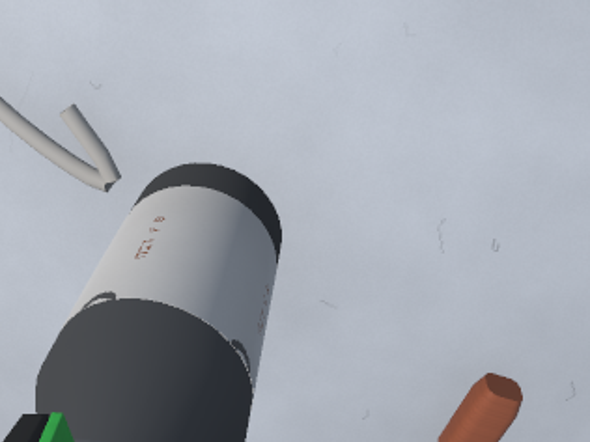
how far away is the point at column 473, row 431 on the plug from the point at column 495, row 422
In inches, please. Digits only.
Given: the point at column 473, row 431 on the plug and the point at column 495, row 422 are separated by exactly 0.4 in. 0.4
